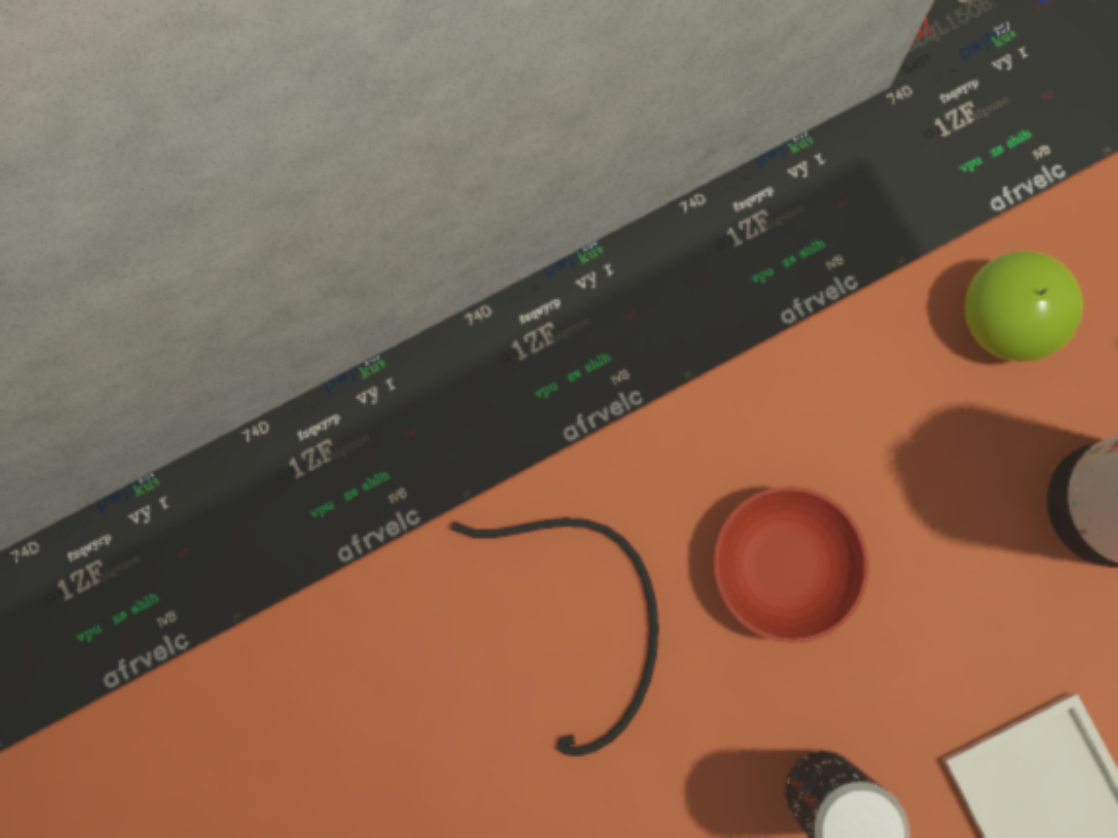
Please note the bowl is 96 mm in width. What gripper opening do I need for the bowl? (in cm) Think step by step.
Physical size = 9.6 cm (your figure)
There's nothing to calculate: the width is 9.6 cm.
